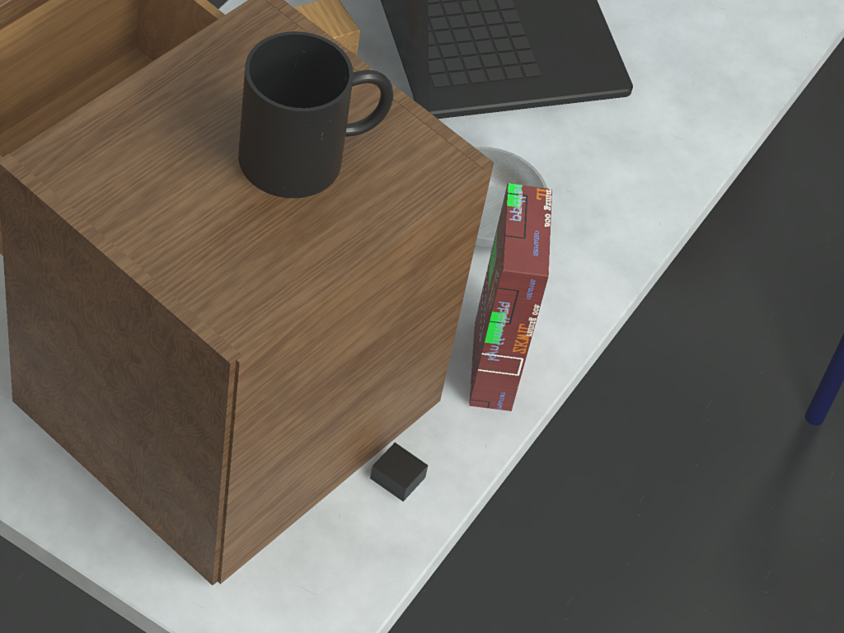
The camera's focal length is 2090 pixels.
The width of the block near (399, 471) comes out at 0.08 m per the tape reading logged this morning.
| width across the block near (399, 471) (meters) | 0.08 |
